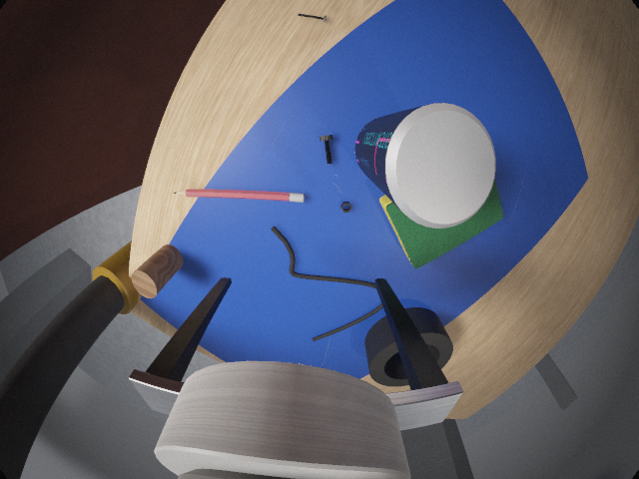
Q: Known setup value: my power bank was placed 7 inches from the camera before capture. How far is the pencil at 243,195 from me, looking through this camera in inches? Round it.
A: 9
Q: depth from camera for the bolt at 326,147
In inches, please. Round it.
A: 8
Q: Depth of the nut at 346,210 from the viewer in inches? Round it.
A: 9
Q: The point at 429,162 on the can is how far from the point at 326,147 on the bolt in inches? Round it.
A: 5
